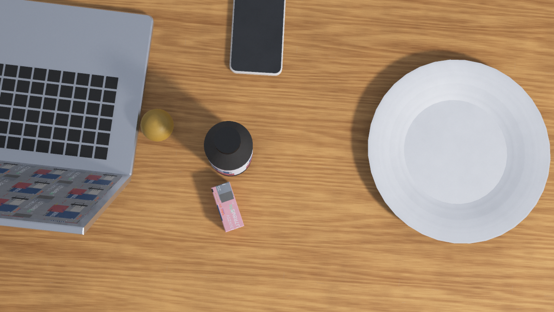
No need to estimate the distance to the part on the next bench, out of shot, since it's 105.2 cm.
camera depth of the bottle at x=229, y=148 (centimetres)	67.1
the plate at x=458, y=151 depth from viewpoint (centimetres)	82
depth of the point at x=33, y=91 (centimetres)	79.2
